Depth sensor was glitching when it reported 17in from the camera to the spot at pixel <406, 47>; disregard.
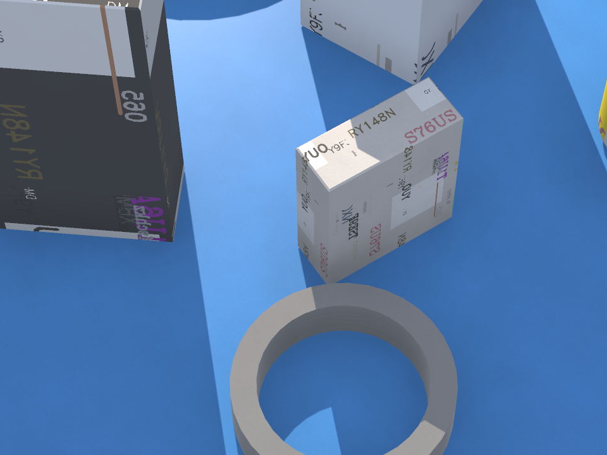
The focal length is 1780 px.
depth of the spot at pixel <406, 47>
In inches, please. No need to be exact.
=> I'd estimate 34in.
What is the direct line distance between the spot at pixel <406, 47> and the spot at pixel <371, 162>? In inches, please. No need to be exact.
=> It's about 5in.
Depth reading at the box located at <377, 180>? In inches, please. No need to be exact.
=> Depth: 30in.
